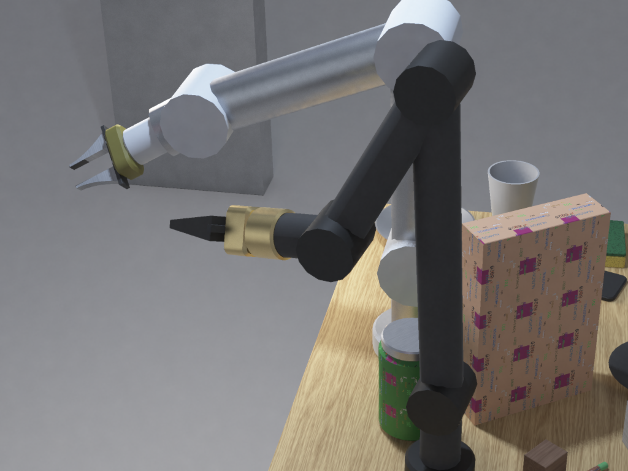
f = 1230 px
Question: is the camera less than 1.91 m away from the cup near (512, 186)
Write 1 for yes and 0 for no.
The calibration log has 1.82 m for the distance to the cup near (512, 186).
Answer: 1.

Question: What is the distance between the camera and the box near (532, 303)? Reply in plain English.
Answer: Depth: 1.43 m.

